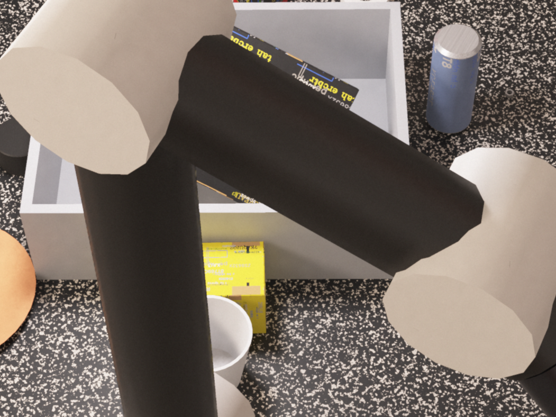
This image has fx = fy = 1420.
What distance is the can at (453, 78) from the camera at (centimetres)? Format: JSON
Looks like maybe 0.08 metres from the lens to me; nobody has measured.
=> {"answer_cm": 157.1}
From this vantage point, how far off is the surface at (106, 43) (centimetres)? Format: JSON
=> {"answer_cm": 80.7}
